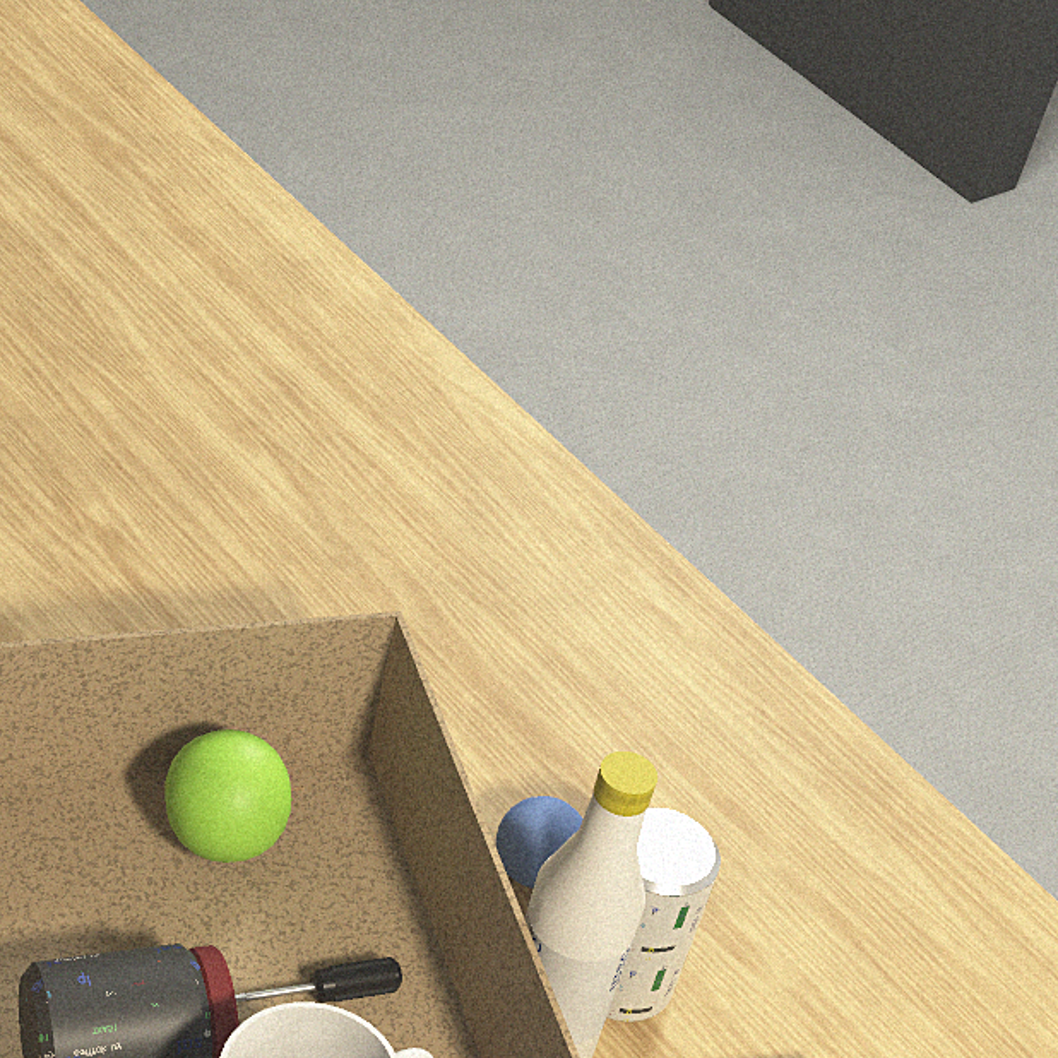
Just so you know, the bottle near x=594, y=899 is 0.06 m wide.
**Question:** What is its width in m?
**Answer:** It's 0.06 m.

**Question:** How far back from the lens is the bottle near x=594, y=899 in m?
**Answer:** 1.28 m from the camera.

